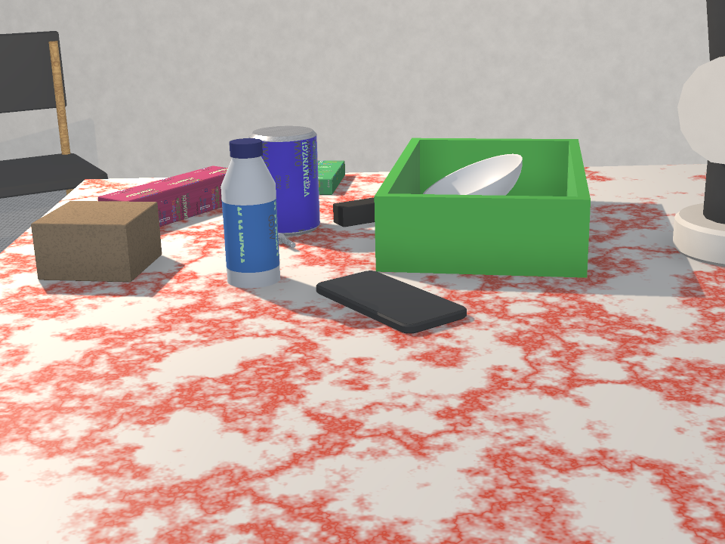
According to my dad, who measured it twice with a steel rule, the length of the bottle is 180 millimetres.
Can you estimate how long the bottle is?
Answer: 180 millimetres
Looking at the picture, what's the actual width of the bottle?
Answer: ~64 millimetres
